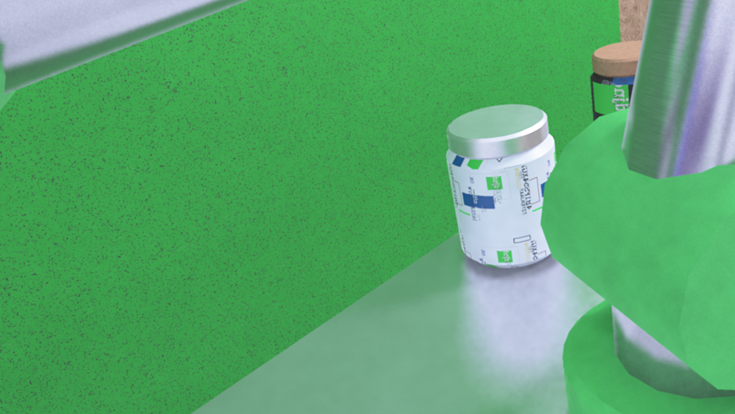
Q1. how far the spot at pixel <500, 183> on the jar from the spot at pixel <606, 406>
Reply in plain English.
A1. Measured point to point, the spot at pixel <500, 183> on the jar and the spot at pixel <606, 406> are 186 mm apart.

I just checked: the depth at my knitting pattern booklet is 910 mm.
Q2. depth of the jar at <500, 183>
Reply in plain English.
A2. Seen from the camera, the jar at <500, 183> lies at a depth of 463 mm.

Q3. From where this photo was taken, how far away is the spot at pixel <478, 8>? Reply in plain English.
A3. The distance between the lens and the spot at pixel <478, 8> is 754 mm.

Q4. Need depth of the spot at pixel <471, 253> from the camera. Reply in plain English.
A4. In camera coordinates, the spot at pixel <471, 253> has a depth of 506 mm.

